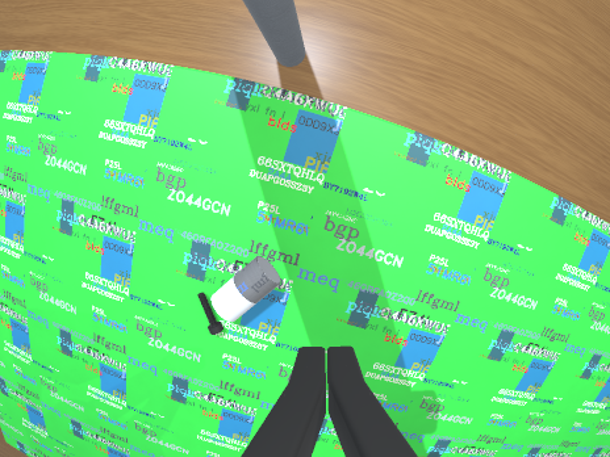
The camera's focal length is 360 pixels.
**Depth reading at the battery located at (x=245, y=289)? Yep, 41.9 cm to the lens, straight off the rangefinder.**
In camera coordinates, the battery located at (x=245, y=289) has a depth of 41.9 cm.

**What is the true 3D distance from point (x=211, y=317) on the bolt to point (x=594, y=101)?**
The straight-line distance between point (x=211, y=317) on the bolt and point (x=594, y=101) is 188.1 cm.

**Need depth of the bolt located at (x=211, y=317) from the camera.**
The bolt located at (x=211, y=317) is at a depth of 46.3 cm.

